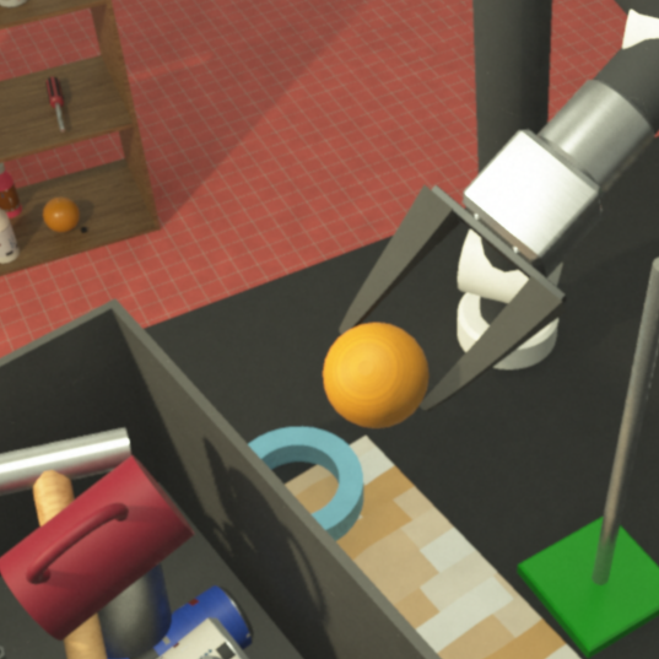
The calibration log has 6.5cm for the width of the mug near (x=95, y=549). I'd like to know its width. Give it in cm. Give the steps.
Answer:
True size ≈ 6.5 cm (given)
Answer: 6.5 cm
